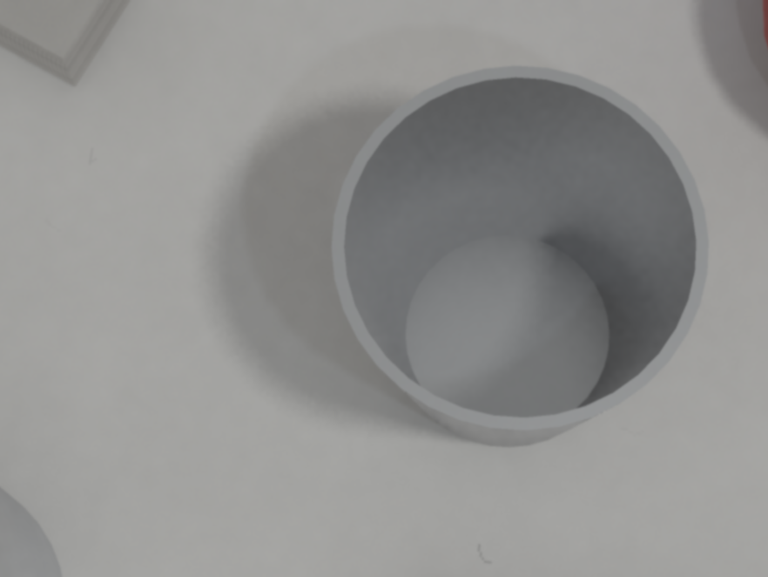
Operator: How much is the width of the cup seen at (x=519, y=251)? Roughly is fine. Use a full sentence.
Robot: Width-wise, the cup seen at (x=519, y=251) comes in at 9 cm.
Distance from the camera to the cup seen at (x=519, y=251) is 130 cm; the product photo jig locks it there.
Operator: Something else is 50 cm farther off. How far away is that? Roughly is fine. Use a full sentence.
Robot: It works out to 180 cm.
